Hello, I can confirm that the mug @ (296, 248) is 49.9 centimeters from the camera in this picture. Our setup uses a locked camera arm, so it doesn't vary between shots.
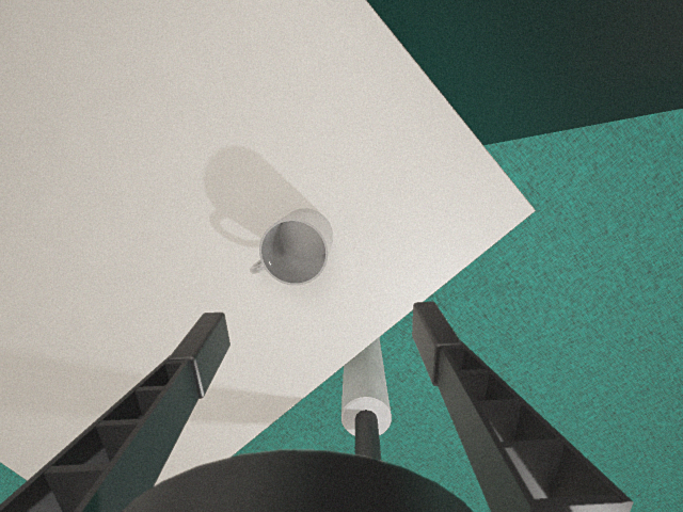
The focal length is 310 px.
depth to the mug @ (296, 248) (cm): 49.9
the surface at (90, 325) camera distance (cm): 55.5
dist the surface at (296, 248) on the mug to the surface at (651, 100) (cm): 55.3
